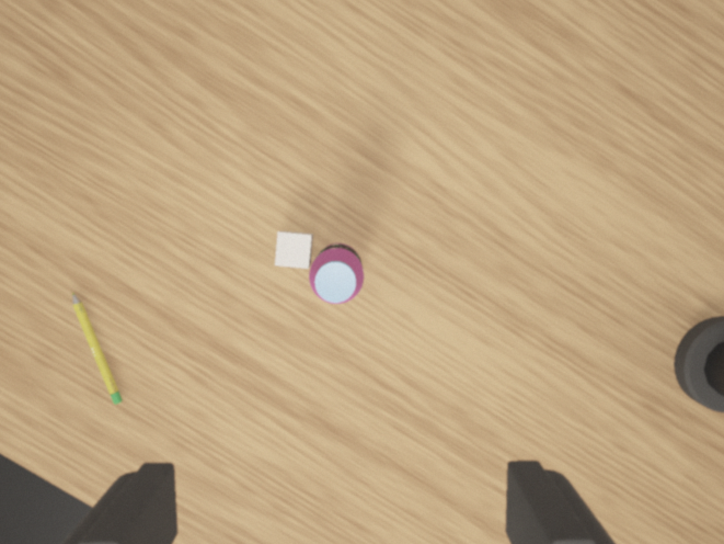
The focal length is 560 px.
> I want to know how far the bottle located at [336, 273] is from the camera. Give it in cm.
41.6 cm
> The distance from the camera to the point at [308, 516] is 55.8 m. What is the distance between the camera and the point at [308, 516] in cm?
About 55.8 cm, going by the photo. Is 55.8 m a typo?
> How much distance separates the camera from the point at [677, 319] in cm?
54.4 cm
